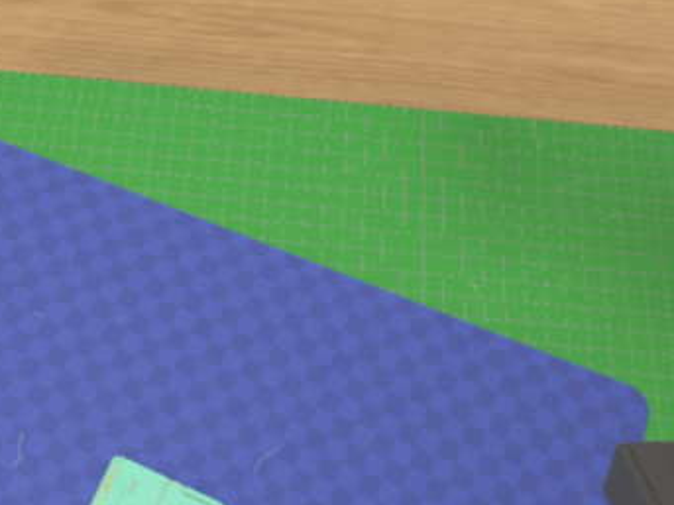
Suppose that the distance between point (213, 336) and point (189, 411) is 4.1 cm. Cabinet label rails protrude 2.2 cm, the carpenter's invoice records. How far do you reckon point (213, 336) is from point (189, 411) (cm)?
4.1 cm

